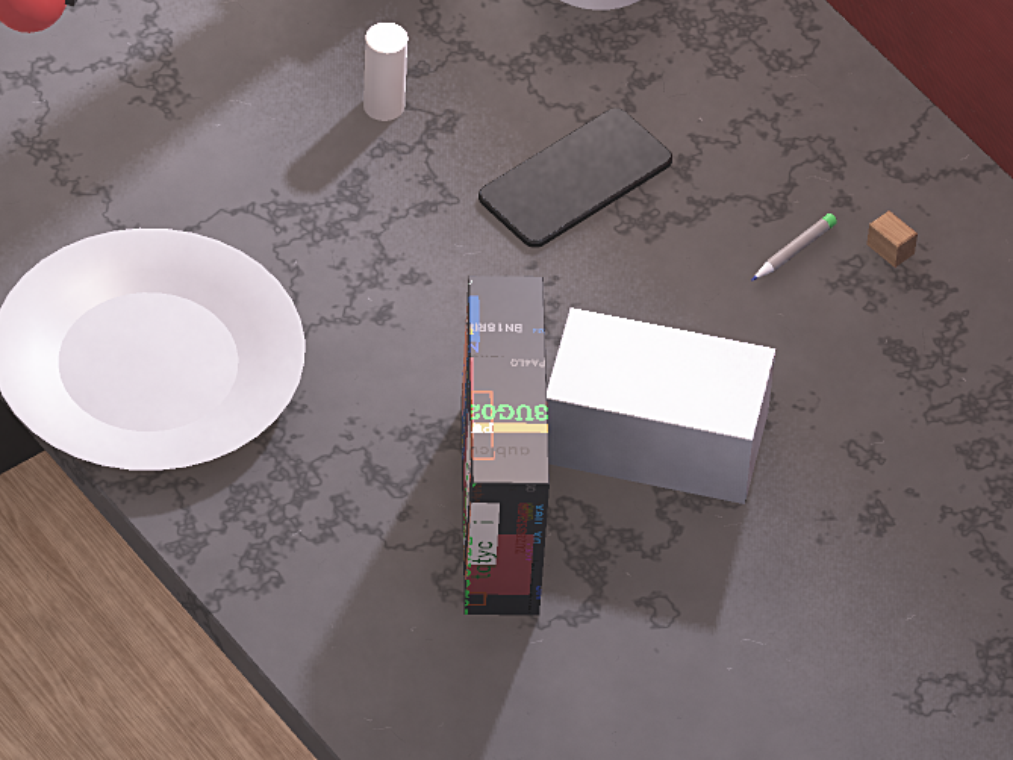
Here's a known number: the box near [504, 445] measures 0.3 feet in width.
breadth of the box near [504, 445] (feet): 0.3
